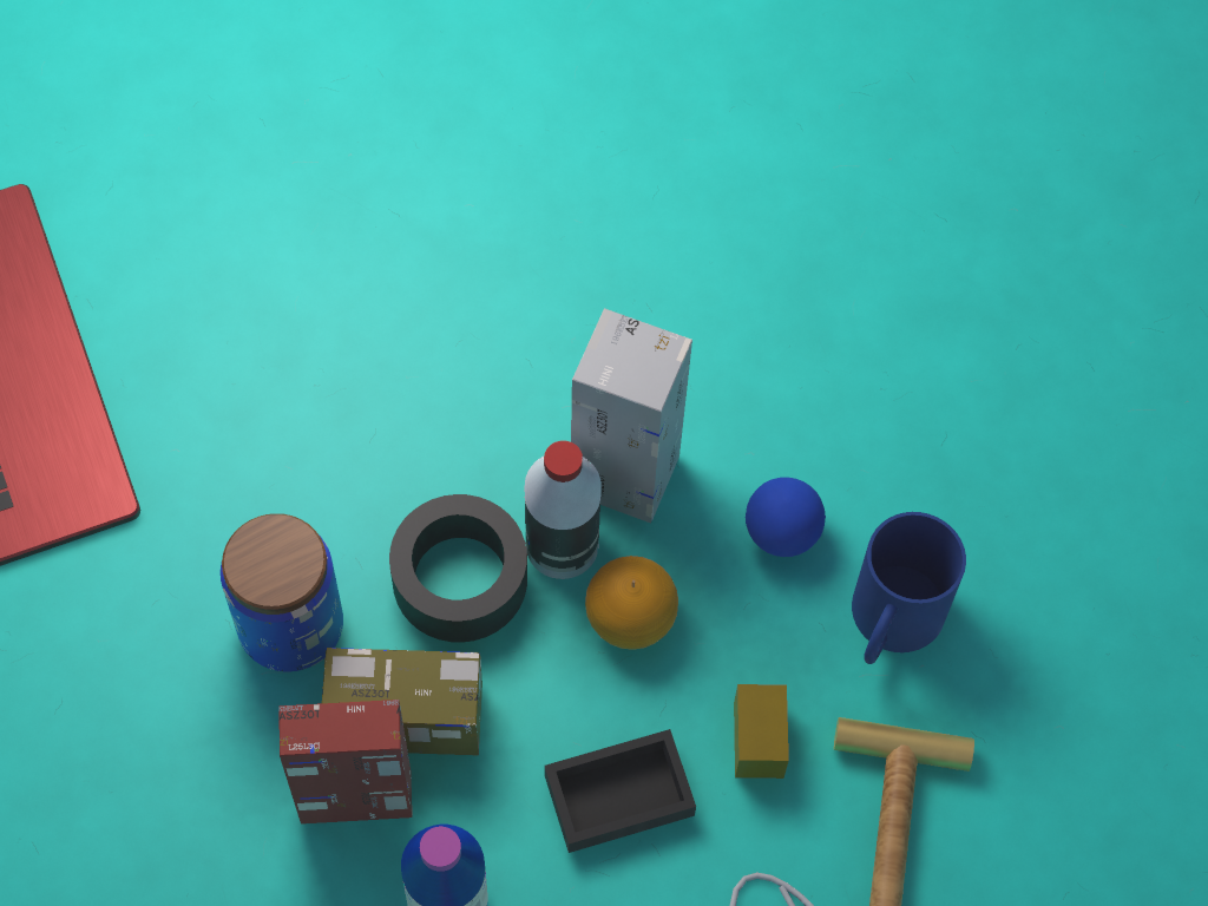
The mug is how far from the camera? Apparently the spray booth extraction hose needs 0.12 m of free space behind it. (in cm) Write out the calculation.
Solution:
Actual size ≈ 7.6 cm
Endpoints: (859, 575), (949, 606)
Size in the image = √((949 − 859)² + (606 − 575)²) = 95 px
Focal length ≈ 2440 px
Distance from the camera = focal length × actual size ÷ size in the image = 2440 × 7.6 ÷ 95 = 195.2 cm
